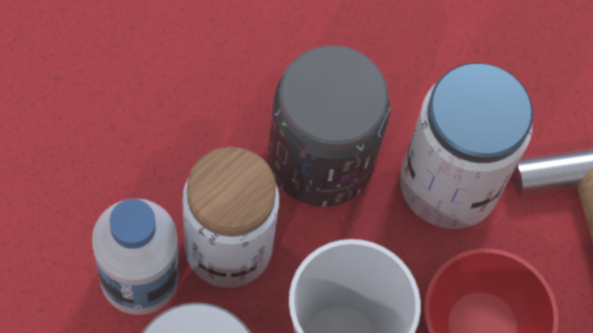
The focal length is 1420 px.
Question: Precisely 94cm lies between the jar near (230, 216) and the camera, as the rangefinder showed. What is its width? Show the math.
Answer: Distance from the camera = 94.0 cm (given)
Endpoints: (183, 217), (276, 217)
Size in pixels = 276 - 183 = 93 px
True size = distance from the camera × size in pixels / focal length = 94.0 × 93 / 1420 = 6.2 cm
